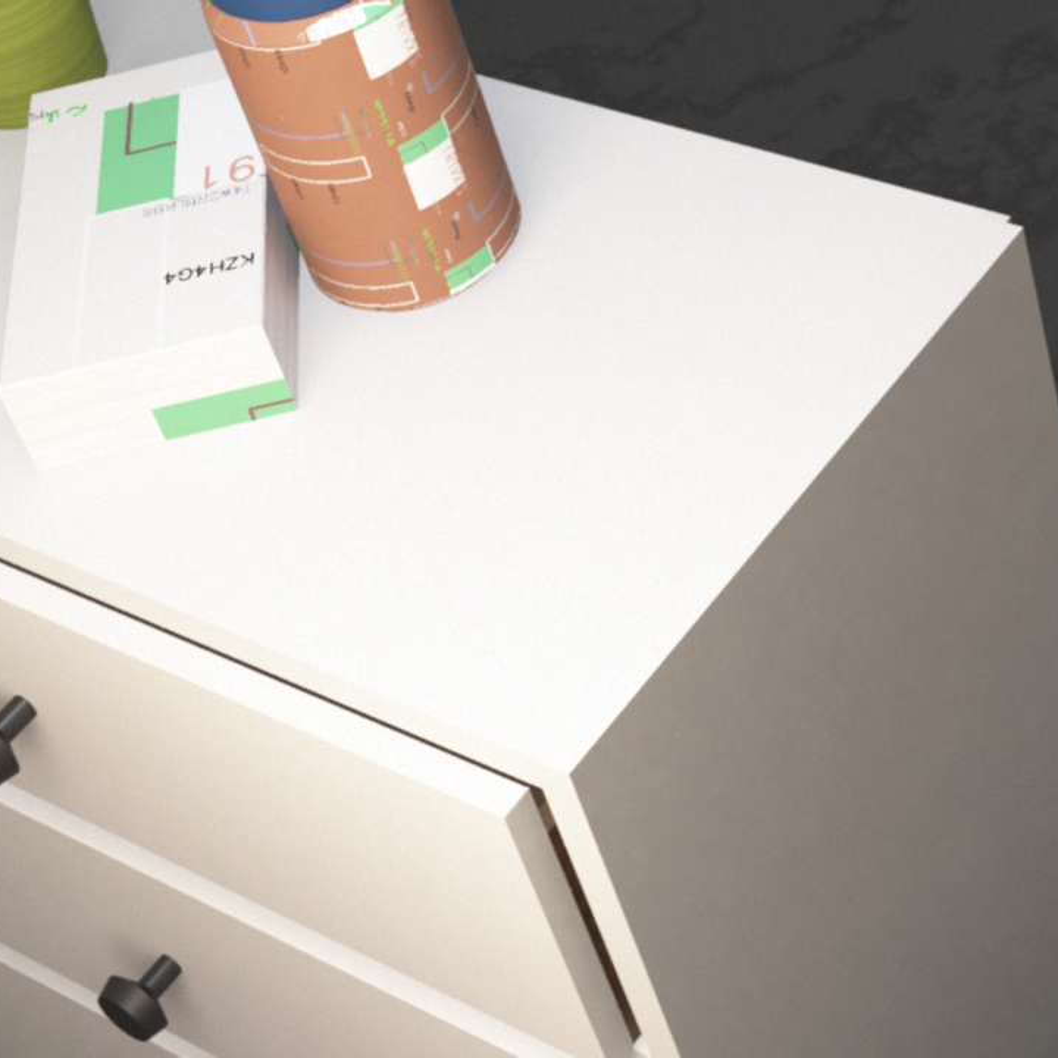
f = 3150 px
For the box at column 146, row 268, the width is 9.3 cm.
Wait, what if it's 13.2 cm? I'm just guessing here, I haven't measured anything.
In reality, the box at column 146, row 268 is 9.3 cm wide.
